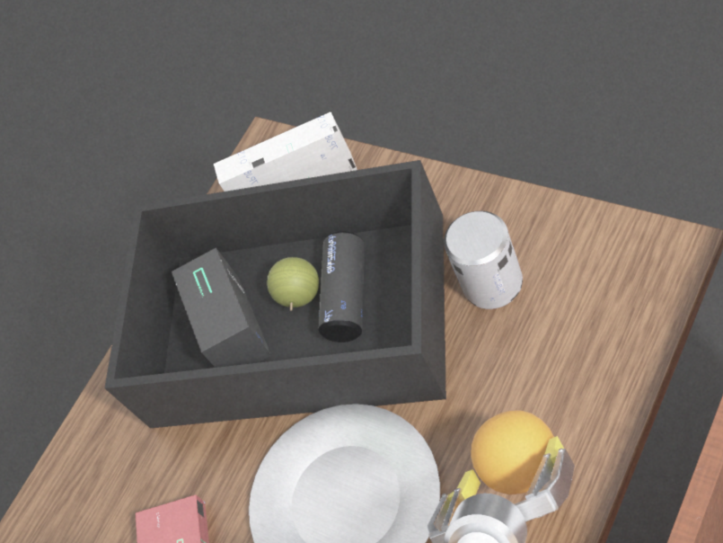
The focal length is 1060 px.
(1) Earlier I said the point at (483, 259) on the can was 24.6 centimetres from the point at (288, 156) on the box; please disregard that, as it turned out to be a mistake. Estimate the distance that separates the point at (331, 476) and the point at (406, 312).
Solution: 22.2 centimetres.
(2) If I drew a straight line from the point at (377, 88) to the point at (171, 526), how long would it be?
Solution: 139.5 centimetres.
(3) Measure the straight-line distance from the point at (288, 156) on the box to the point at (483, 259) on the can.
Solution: 33.7 centimetres.
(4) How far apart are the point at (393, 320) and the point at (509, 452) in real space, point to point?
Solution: 33 centimetres.
